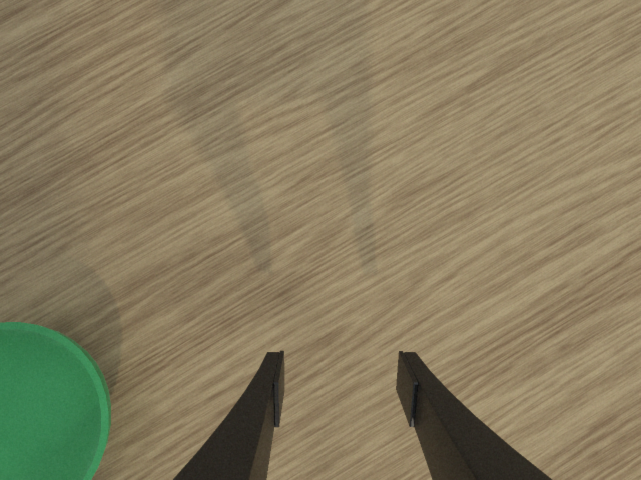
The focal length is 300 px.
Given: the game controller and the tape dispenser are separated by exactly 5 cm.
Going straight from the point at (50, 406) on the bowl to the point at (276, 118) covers 17 cm.
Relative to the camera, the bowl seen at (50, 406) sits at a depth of 14 cm.
